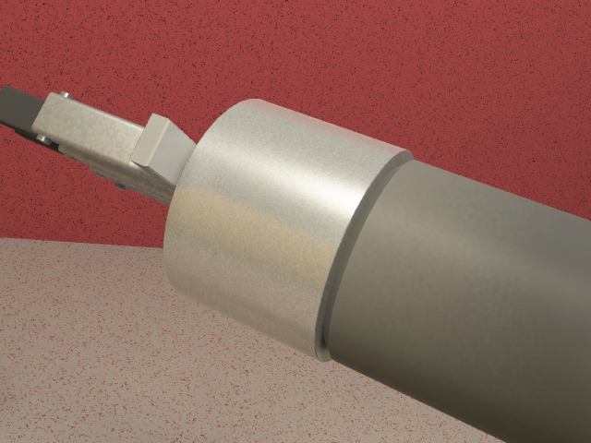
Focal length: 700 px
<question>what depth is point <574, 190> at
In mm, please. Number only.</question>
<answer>3267</answer>
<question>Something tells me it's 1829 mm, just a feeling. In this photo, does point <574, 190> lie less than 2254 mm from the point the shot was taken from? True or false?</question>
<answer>False</answer>
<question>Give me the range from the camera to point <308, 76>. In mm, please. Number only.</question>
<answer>2634</answer>
